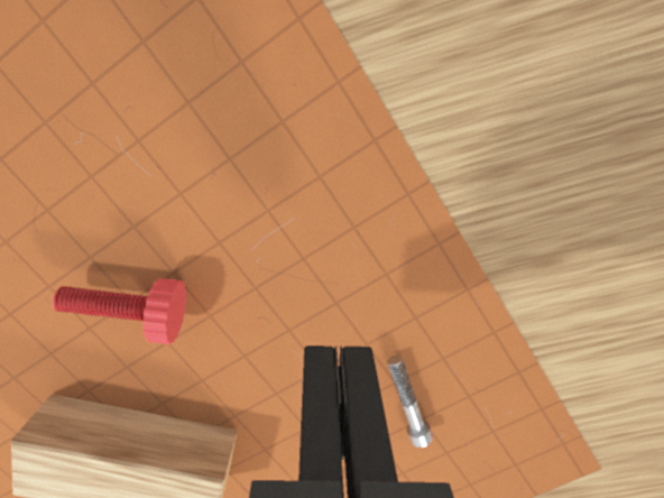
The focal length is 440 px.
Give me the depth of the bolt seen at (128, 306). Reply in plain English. About 193 millimeters.
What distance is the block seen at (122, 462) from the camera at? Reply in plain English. The camera is 208 millimeters from the block seen at (122, 462).
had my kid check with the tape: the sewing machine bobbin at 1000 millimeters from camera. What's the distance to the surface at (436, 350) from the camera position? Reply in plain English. Its depth is about 224 millimeters.
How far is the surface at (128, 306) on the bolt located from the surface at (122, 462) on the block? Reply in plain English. Looks like 77 millimeters.
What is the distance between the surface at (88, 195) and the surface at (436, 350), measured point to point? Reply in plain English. My estimate is 181 millimeters.
